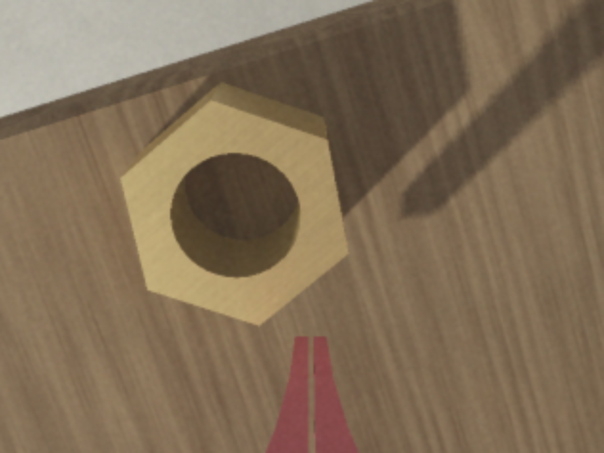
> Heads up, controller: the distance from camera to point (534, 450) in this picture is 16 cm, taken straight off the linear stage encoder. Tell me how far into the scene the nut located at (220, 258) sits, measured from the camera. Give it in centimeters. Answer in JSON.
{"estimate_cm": 13.6}
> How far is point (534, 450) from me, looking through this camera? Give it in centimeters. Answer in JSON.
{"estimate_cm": 16}
